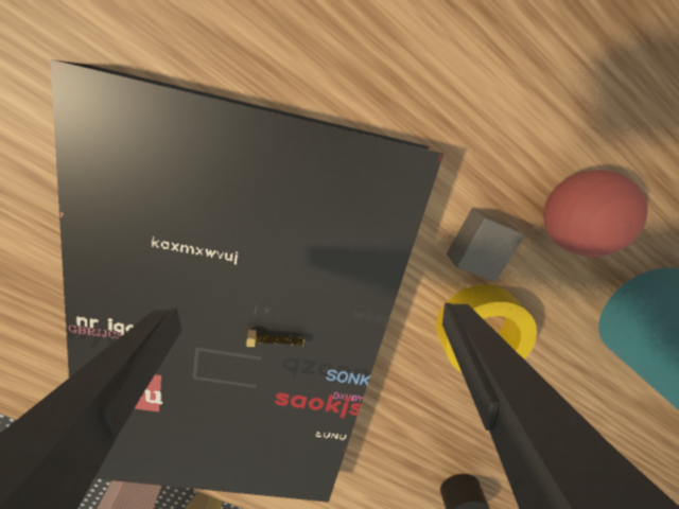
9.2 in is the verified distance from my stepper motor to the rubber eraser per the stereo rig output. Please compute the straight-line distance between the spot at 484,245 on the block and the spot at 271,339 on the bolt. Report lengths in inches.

4.4

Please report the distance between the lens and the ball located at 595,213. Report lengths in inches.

6.2

